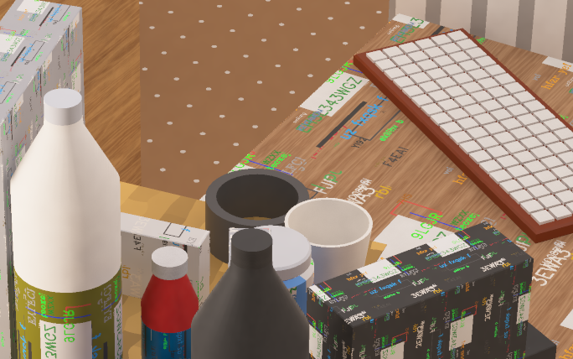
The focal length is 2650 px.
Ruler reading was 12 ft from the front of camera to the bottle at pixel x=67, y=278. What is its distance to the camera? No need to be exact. 12 ft
